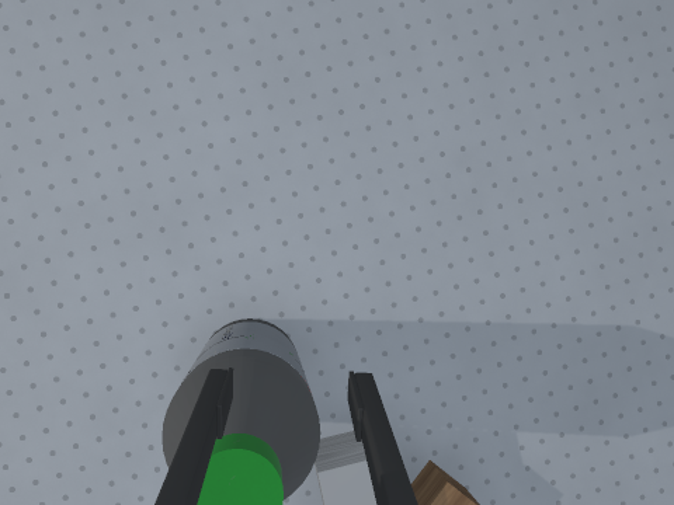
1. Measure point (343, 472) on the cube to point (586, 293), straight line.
20.8 cm
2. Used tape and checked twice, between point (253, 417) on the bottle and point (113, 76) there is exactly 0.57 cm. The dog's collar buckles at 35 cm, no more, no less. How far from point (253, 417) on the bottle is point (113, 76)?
About 24.3 cm, going by the photo. Is 0.57 cm a typo?
